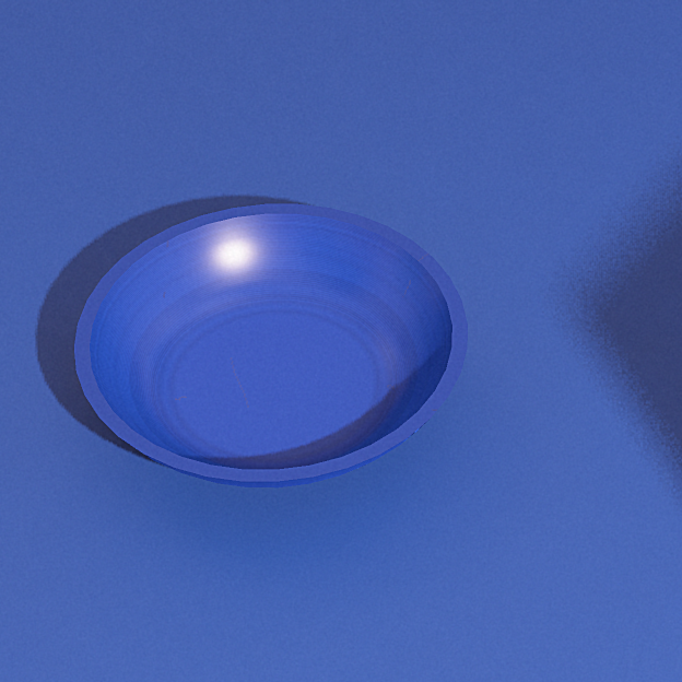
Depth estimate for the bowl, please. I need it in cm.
52.4
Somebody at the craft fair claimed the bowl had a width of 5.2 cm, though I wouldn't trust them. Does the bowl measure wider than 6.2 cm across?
yes
